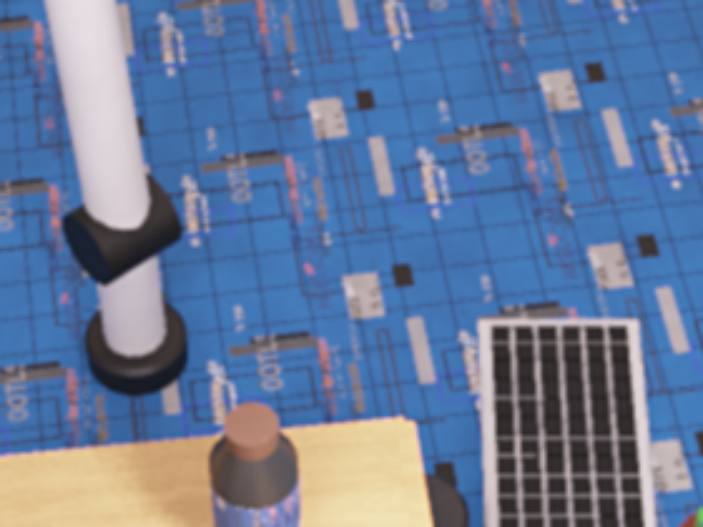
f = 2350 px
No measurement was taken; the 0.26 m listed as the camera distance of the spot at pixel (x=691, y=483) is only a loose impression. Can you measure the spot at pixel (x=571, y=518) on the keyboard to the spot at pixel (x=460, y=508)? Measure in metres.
~0.09 m
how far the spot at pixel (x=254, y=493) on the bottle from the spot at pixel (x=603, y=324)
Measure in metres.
~0.7 m
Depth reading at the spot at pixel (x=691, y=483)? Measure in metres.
~1.85 m
